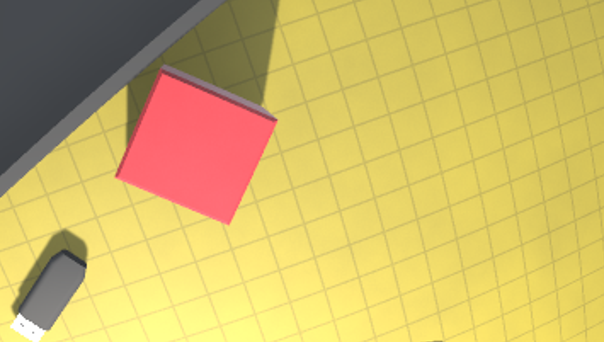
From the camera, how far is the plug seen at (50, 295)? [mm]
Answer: roughly 244 mm
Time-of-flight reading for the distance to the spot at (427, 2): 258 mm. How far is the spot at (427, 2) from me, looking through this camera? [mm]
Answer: 258 mm
